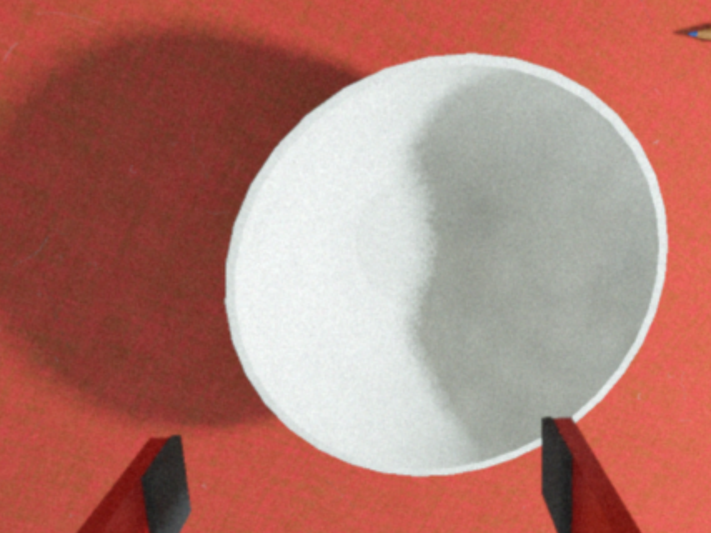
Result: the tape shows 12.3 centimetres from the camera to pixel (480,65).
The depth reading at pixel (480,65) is 12.3 centimetres.
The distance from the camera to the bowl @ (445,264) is 18.2 centimetres.
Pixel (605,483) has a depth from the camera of 6.9 centimetres.
